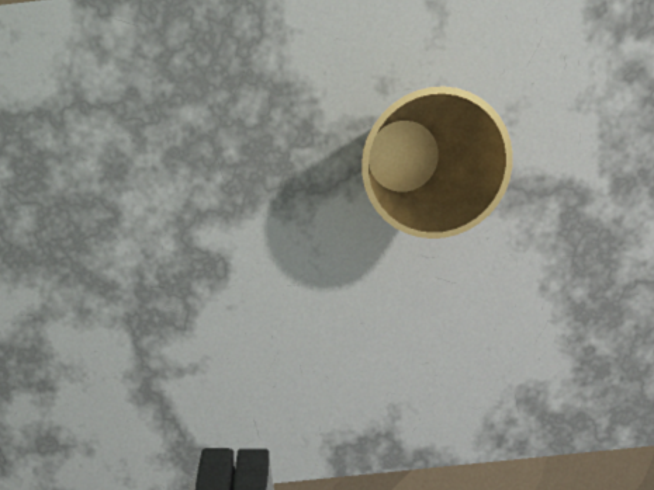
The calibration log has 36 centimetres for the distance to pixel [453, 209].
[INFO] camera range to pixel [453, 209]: 36 centimetres
